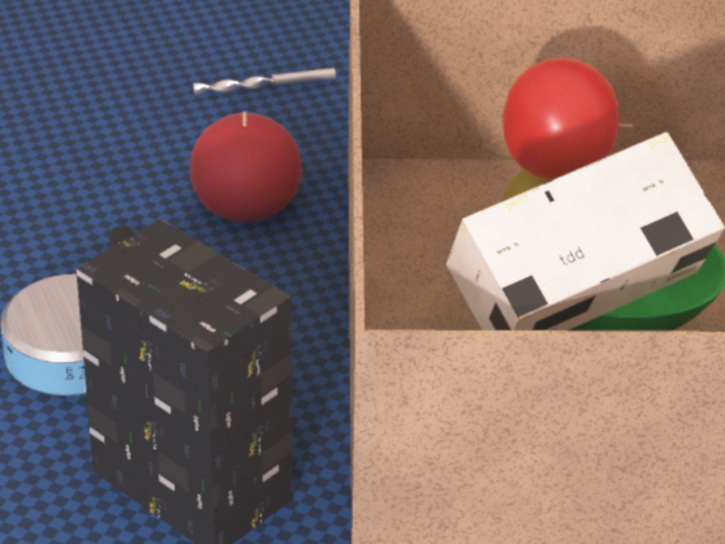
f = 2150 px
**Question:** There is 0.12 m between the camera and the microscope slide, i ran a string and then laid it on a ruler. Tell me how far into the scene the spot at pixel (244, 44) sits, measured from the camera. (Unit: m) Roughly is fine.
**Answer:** about 1.65 m

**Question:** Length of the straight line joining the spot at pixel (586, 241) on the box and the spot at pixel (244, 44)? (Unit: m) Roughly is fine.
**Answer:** about 0.54 m

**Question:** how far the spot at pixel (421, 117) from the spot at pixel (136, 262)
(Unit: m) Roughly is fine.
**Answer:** about 0.38 m

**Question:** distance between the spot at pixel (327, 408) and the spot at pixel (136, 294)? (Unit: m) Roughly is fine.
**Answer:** about 0.2 m

